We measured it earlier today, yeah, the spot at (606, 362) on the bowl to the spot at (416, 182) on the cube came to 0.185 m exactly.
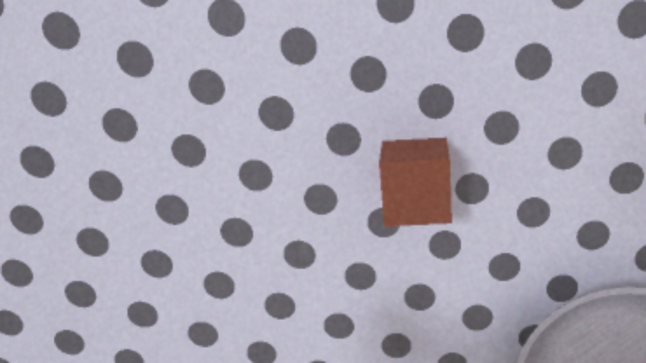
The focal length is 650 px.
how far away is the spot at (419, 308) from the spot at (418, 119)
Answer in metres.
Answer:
0.122 m
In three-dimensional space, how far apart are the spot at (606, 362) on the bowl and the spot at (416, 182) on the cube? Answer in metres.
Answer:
0.185 m
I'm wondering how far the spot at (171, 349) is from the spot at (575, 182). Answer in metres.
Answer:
0.275 m
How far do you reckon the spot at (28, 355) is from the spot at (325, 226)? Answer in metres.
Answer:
0.22 m
